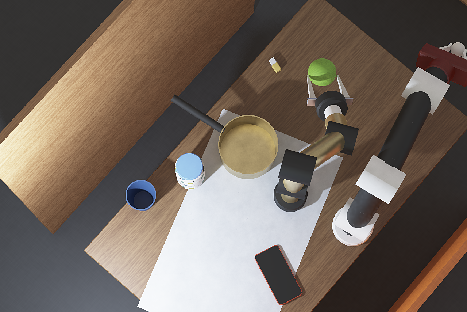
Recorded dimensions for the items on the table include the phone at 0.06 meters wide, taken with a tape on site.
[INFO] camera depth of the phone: 2.96 meters.
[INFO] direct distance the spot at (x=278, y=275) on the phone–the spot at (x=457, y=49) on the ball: 0.64 meters.
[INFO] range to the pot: 3.02 meters.
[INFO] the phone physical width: 0.06 meters.
